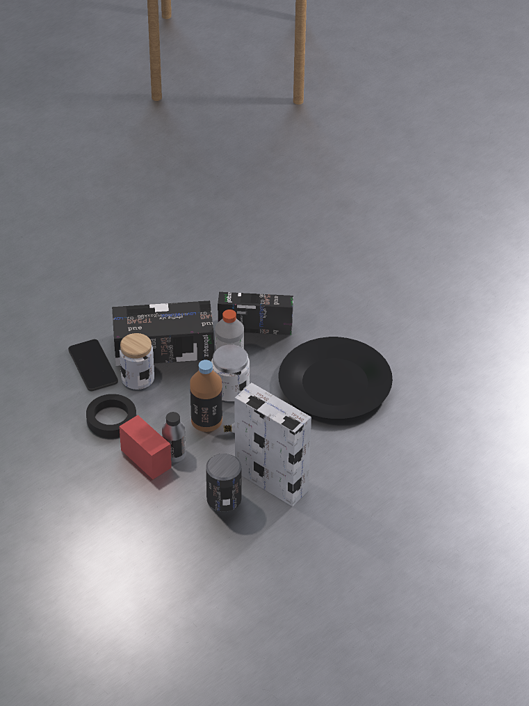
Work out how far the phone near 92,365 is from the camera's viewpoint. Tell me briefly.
405cm.

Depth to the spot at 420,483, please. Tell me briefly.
382cm.

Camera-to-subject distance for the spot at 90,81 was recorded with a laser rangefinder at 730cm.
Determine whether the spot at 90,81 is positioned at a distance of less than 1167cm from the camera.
Yes.

